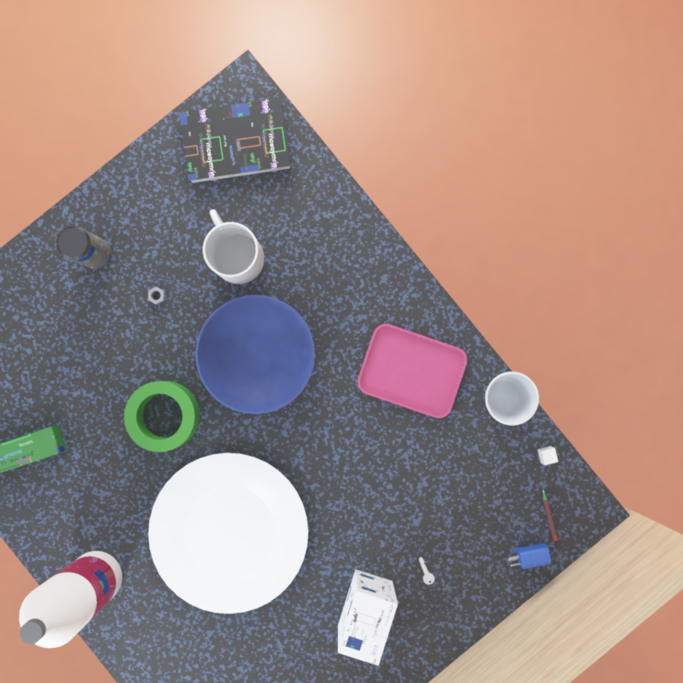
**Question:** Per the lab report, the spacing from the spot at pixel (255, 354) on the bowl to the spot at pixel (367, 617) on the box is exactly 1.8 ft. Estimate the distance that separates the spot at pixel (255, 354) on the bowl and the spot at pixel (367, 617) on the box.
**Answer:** 1.8 ft

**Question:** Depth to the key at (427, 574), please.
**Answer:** 5.7 ft

